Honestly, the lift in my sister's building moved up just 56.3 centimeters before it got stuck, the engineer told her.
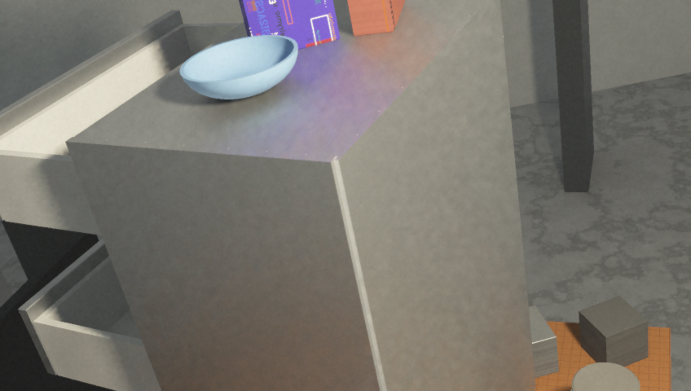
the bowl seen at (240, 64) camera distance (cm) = 71.1
